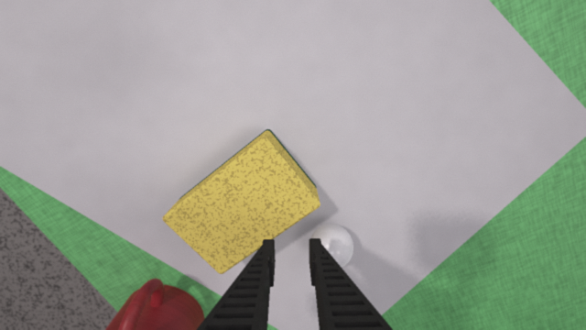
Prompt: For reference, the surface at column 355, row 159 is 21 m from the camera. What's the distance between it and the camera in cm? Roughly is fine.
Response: I think there's been a mix-up: it looks like 21 centimetres, not 21 m.

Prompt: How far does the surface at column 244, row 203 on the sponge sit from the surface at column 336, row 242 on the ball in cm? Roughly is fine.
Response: 7 centimetres

